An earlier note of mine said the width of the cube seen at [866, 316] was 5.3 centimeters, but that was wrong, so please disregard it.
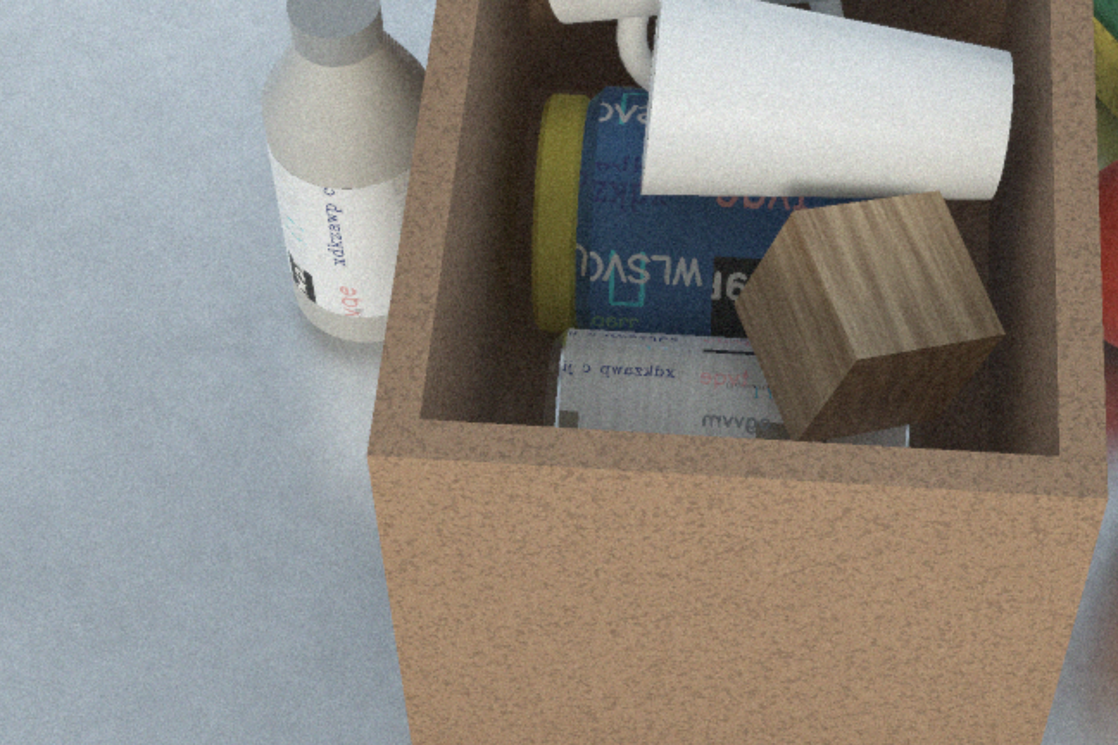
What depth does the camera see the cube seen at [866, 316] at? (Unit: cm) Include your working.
Physical size ≈ 7.3 cm
Opposite edges: (758, 359), (973, 269)
Size in the image = √((973 - 758)² + (359 - 269)²) = 233 px
Focal length ≈ 2600 px
Distance = focal length · physical size / size in the image = 2600 · 7.3 / 233 = 81.5 cm
